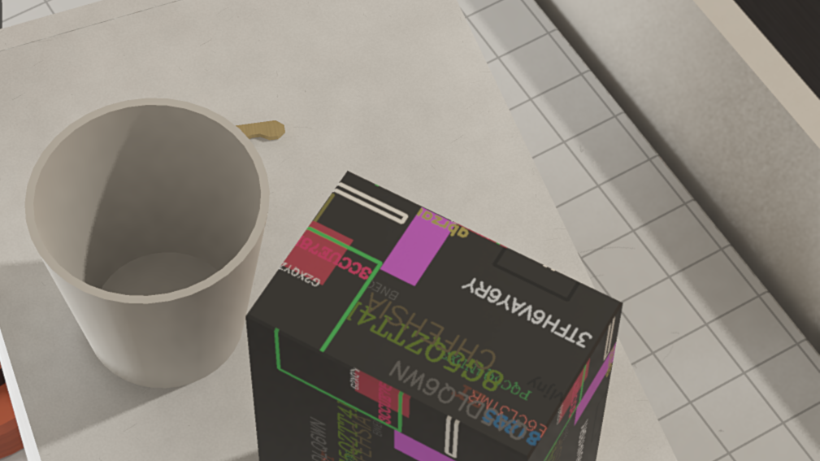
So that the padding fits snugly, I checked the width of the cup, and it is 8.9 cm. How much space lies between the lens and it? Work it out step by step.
Real span = 8.9 cm (your figure)
Endpoints: (61, 293), (267, 177)
Apparent span = √((267 − 61)² + (293 − 177)²) = 236 px
Focal length ≈ 2340 px
Distance from the camera = focal length × real span / apparent span = 2340 × 8.9 / 236 = 88.2 cm
